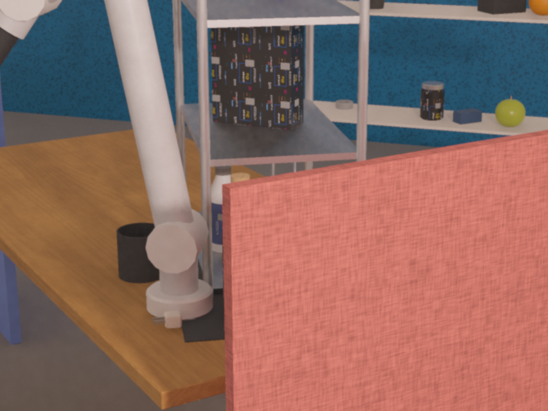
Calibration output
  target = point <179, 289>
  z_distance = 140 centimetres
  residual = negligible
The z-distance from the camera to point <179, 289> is 140 centimetres.
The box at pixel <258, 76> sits 157 centimetres from the camera.
